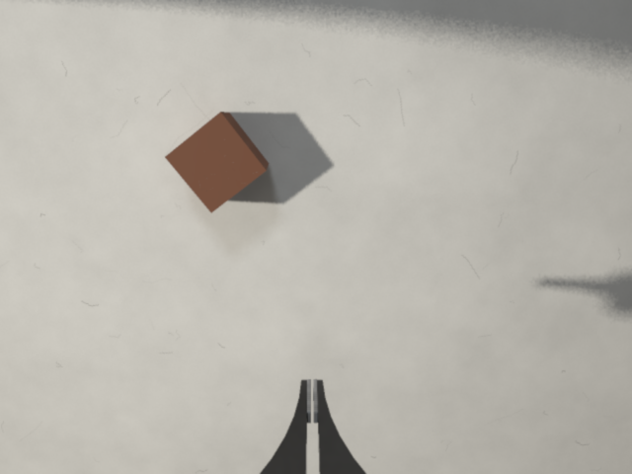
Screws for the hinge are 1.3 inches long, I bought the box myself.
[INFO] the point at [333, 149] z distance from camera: 11.3 inches
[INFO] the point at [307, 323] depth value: 12.4 inches
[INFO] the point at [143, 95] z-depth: 10.7 inches
